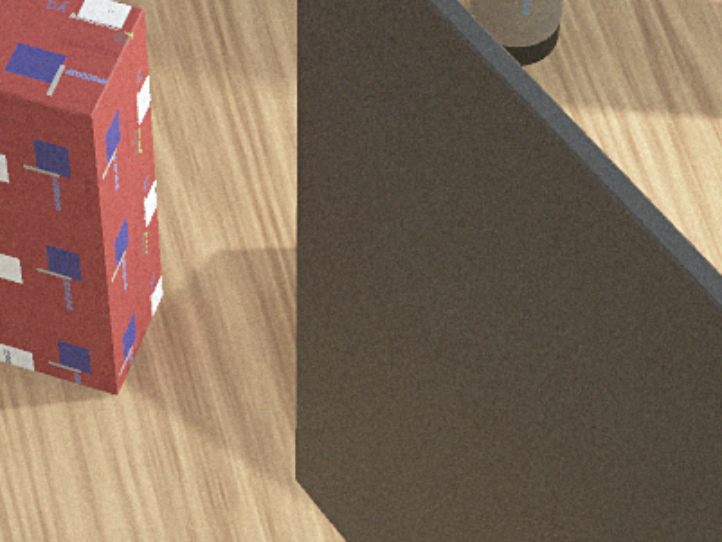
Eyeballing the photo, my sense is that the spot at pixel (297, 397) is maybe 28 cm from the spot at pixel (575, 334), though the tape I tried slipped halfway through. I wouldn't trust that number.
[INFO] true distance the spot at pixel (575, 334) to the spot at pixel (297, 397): 26 cm.
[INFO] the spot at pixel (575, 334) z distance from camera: 87 cm.
